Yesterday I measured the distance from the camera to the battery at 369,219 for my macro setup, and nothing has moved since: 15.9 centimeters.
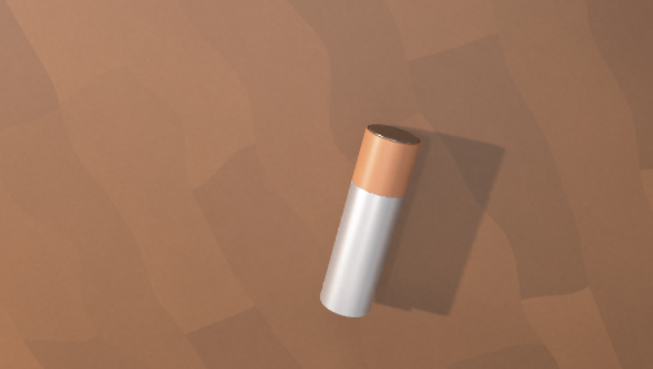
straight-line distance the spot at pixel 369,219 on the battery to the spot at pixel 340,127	2.3 centimeters
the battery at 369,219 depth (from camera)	15.9 centimeters
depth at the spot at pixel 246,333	18.6 centimeters
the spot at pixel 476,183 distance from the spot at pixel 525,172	1.2 centimeters
